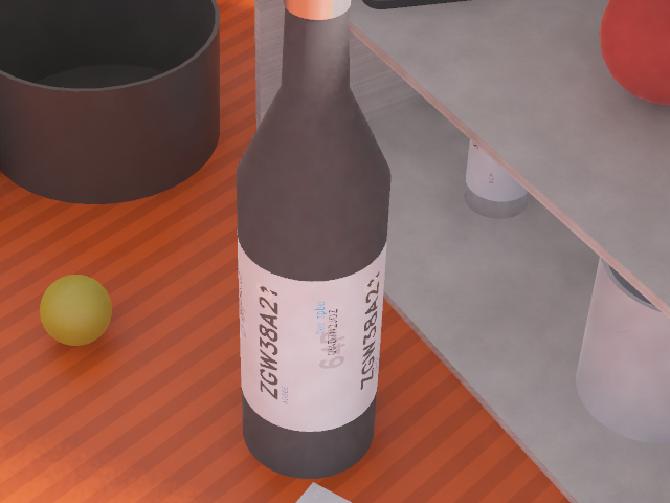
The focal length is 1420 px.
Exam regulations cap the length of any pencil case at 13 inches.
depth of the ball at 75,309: 33 inches.
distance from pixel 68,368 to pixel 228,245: 6 inches.
